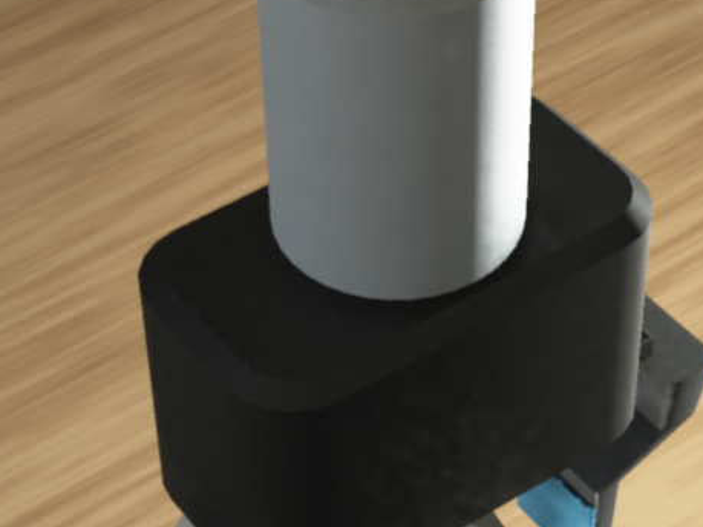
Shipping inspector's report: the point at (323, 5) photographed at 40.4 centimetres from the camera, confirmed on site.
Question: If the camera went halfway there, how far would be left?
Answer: 20.2 centimetres

